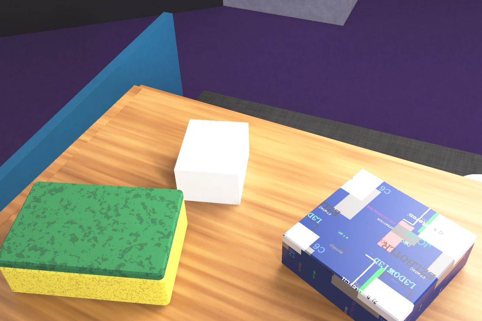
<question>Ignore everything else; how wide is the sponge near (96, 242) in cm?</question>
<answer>6.9 centimeters.</answer>
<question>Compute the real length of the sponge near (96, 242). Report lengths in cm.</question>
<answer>10.2 centimeters.</answer>
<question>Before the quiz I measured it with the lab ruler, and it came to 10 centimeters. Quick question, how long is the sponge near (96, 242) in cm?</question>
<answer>10 centimeters.</answer>
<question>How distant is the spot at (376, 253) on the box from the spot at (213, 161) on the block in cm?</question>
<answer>11.6 centimeters.</answer>
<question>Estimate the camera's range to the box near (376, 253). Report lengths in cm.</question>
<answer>28.9 centimeters.</answer>
